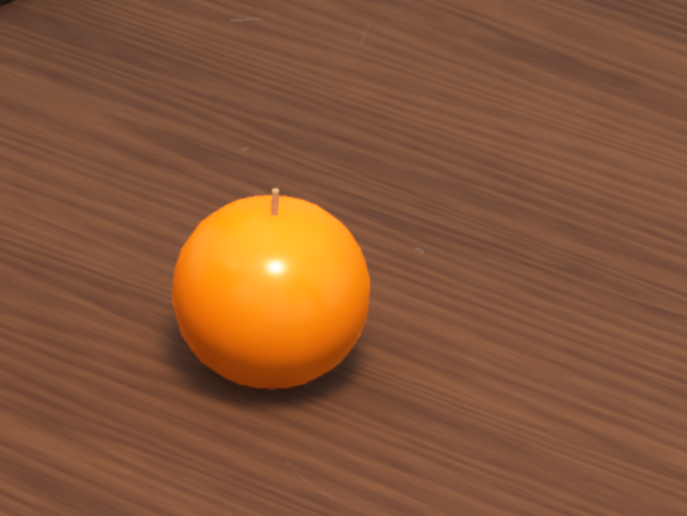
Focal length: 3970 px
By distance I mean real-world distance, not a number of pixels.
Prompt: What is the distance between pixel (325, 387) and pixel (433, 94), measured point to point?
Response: 0.22 meters

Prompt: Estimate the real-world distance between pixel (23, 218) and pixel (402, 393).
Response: 0.18 meters

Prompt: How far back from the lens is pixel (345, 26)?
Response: 1.69 meters

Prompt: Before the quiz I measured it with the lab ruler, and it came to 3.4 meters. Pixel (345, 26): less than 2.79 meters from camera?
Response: no

